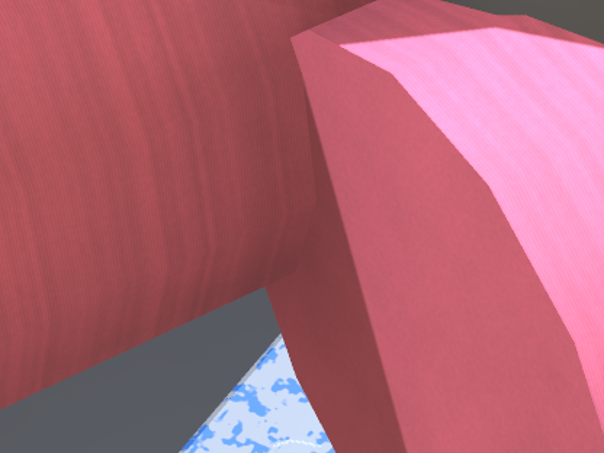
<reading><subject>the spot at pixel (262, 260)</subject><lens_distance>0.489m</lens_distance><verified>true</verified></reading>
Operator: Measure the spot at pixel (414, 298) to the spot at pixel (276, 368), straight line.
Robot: Taking depth into account, the spot at pixel (414, 298) and the spot at pixel (276, 368) are 0.271m apart.
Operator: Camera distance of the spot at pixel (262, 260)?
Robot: Measured from the camera, the spot at pixel (262, 260) is 0.489m away.
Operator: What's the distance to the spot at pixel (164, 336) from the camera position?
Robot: The spot at pixel (164, 336) sits 1.806m from the camera.
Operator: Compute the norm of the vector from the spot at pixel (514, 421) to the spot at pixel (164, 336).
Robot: A straight line from the spot at pixel (514, 421) to the spot at pixel (164, 336) would be 1.37m long.
